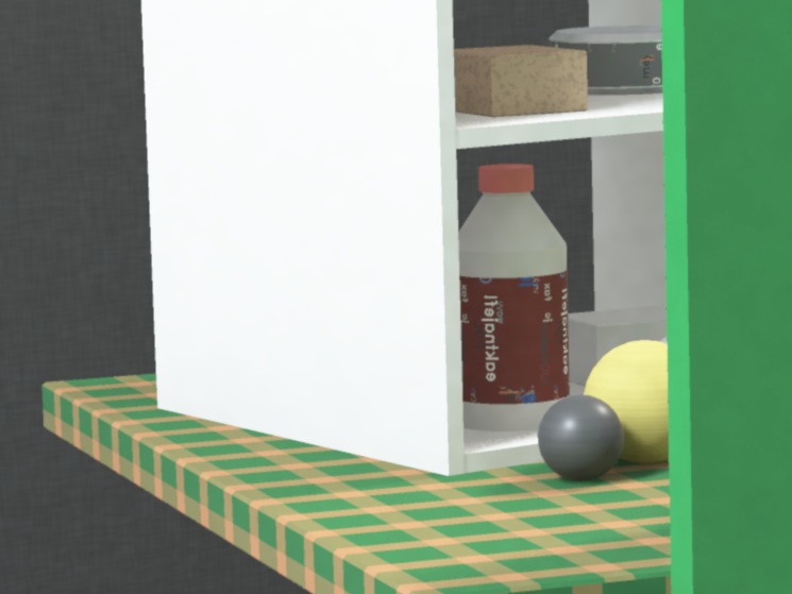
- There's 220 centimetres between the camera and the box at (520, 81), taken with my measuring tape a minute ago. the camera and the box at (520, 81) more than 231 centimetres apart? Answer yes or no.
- No
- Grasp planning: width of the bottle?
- 6 centimetres wide.
